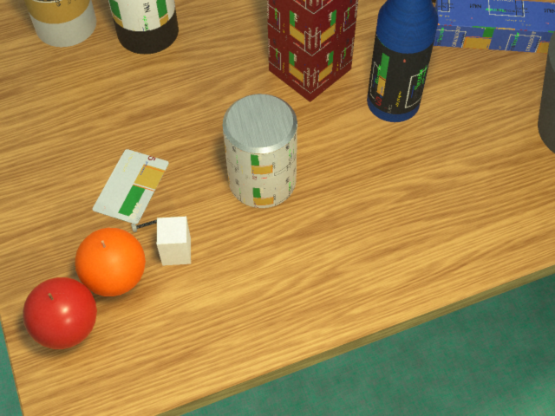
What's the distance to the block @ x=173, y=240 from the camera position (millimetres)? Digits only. 818
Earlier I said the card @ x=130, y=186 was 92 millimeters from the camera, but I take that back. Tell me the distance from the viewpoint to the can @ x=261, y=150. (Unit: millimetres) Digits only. 799
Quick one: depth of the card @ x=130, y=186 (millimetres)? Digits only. 906
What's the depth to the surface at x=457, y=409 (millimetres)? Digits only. 1599
